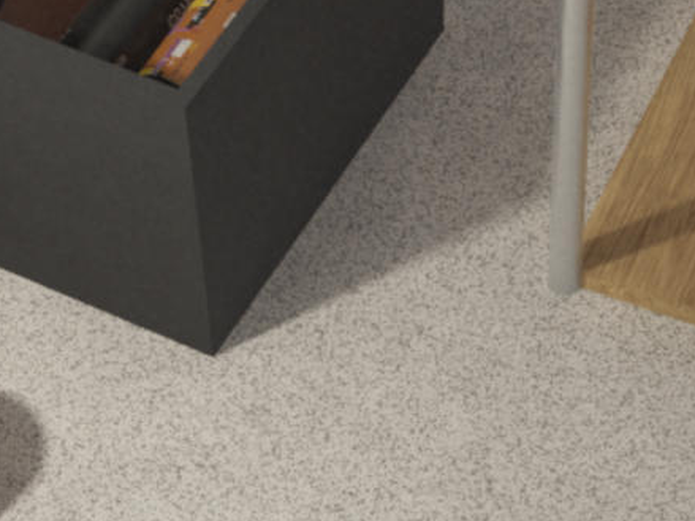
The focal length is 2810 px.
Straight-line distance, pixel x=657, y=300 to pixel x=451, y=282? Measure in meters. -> 0.12 m.
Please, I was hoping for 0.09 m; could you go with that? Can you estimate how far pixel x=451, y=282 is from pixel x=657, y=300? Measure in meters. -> 0.12 m.
